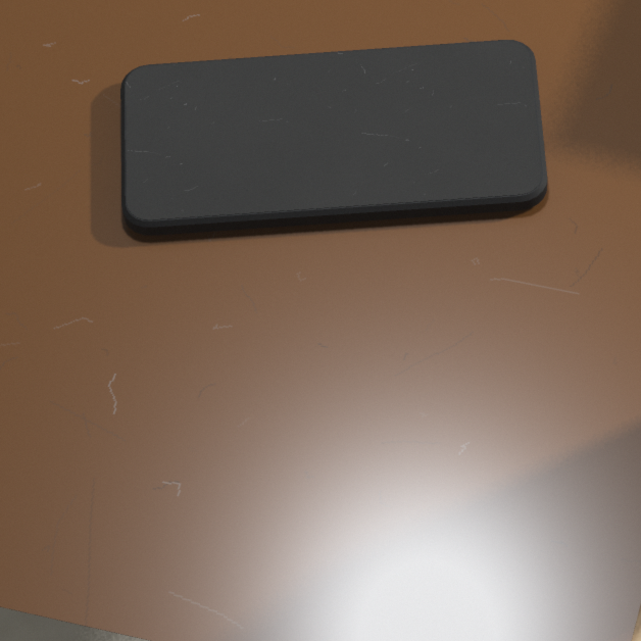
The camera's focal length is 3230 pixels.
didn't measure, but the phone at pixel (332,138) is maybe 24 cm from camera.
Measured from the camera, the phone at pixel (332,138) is 114 cm away.
